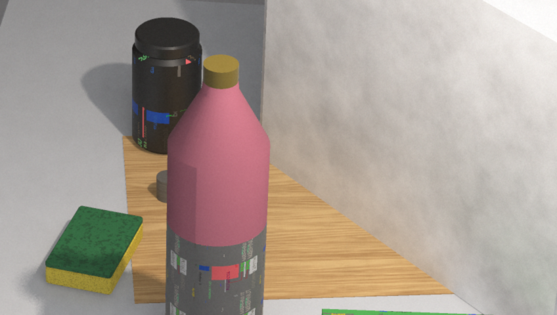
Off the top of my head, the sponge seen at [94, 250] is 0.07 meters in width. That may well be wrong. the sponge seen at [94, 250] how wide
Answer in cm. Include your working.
Distance ≈ 198.6 cm
Endpoints: (57, 242), (131, 256)
Size in the image = √((131 − 57)² + (256 − 242)²) = 75 px
Focal length ≈ 2060 px
Physical size = distance × size in the image ÷ focal length = 198.6 × 75 ÷ 2060 = 7.2 cm
